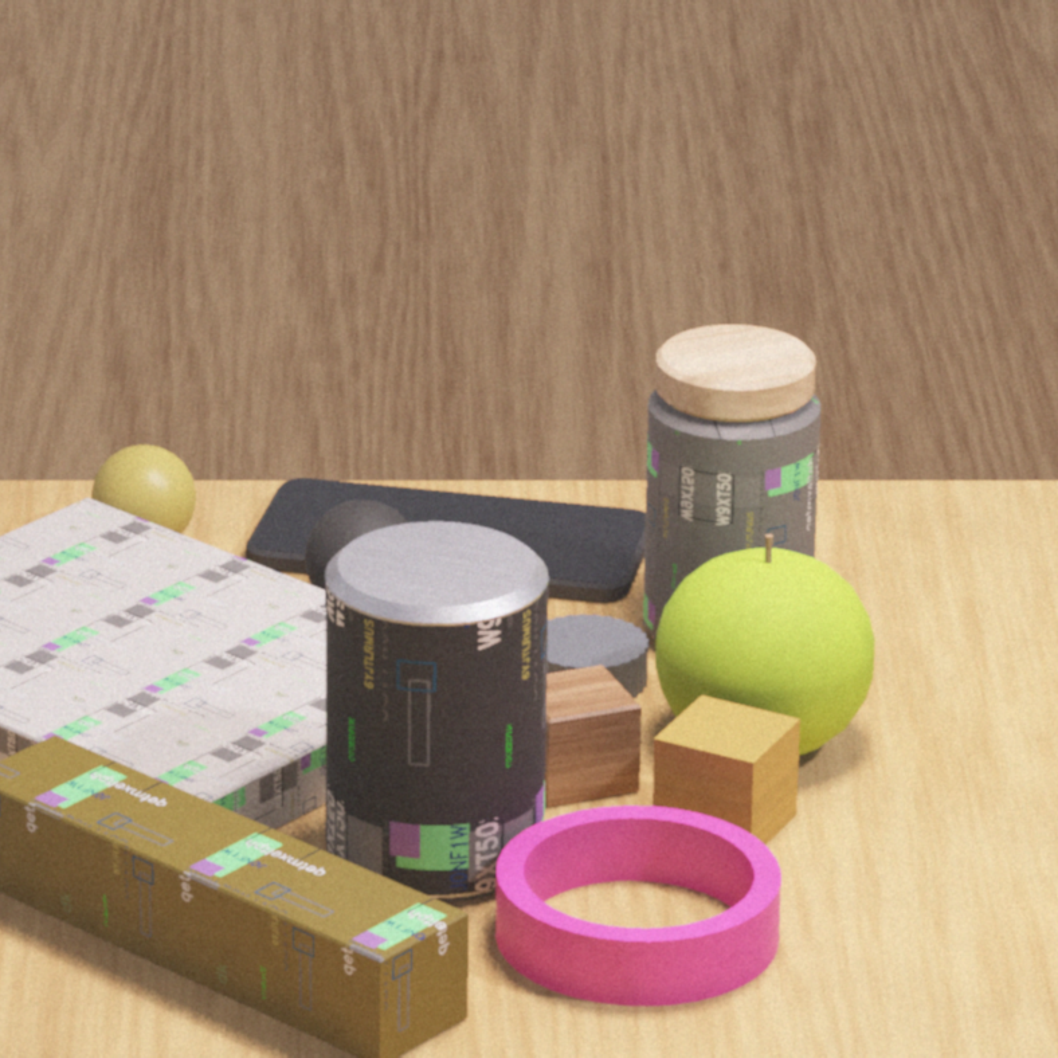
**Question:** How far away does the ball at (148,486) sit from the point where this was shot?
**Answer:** About 2.13 m.

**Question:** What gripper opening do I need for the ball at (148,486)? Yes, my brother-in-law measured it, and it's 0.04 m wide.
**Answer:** 0.04 m.

